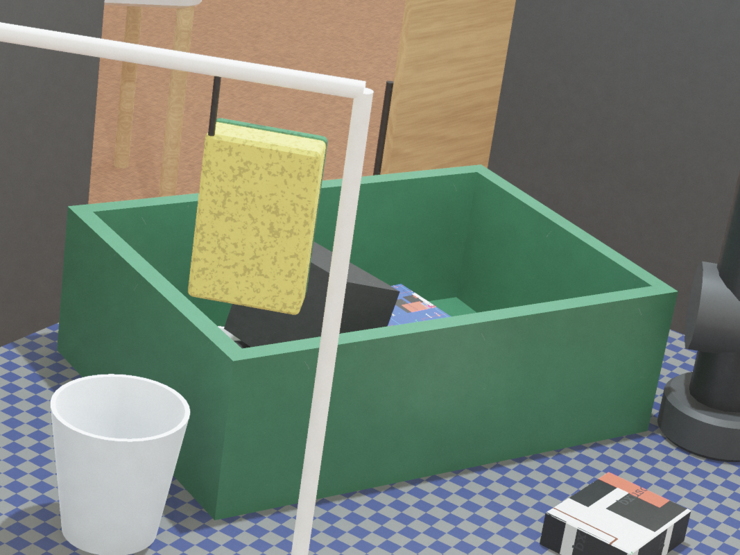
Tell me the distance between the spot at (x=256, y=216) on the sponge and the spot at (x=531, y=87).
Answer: About 113.6 centimeters, straight-line.
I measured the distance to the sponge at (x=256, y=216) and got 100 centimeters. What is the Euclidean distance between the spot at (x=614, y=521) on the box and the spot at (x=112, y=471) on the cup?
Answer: It comes to 37.1 centimeters.
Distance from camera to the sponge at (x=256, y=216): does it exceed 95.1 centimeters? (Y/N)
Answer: Y
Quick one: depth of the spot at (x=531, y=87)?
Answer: The depth is 217.6 centimeters.
